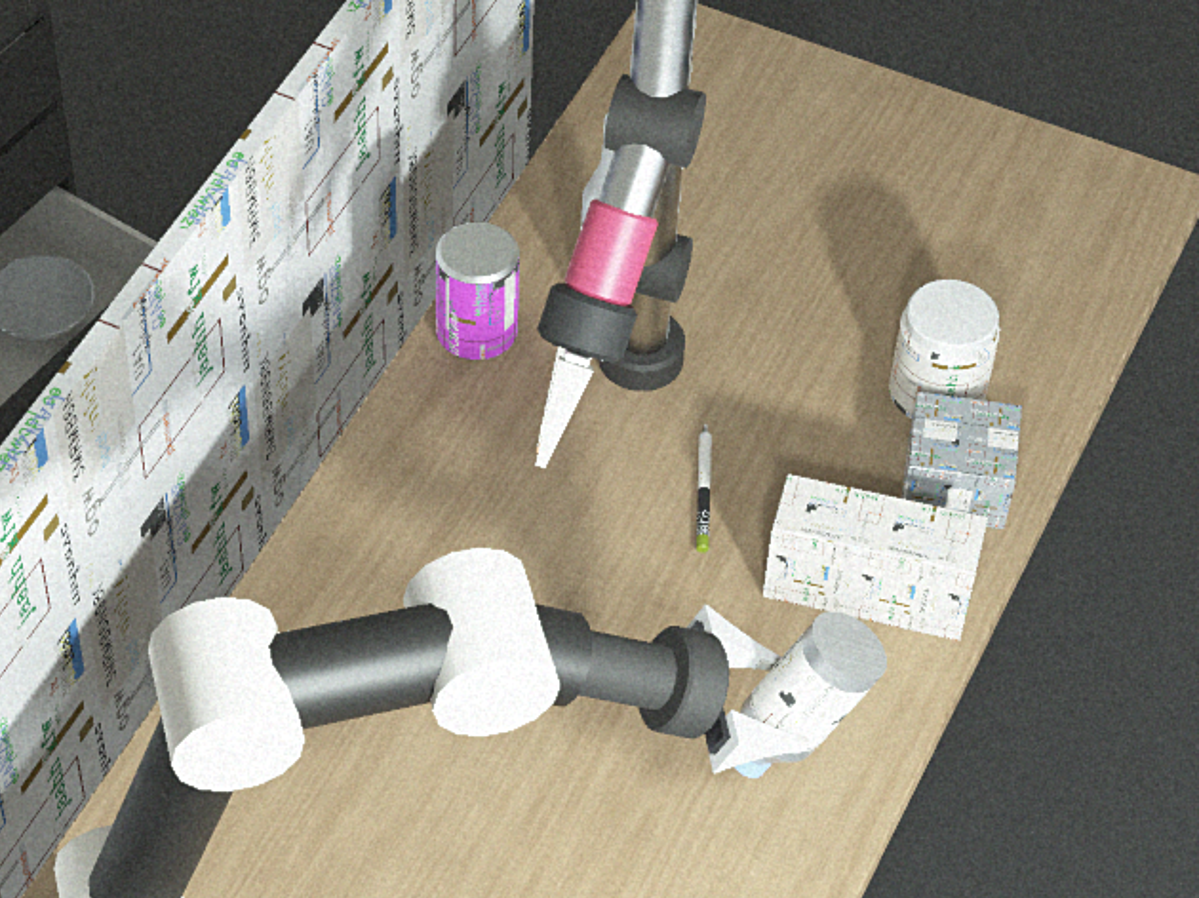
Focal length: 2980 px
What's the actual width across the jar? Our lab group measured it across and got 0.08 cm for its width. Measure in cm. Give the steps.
0.08 cm can't be right, so I'll go by the picture.
Distance ≈ 258.2 cm
Edge pixels: (896, 342), (992, 359)
Span in pixels = sqrt((992 - 896)^2 + (359 - 342)^2) = 97 px
Real span = distance * span in pixels / focal length = 258.2 * 97 / 2980 = 8.4 cm
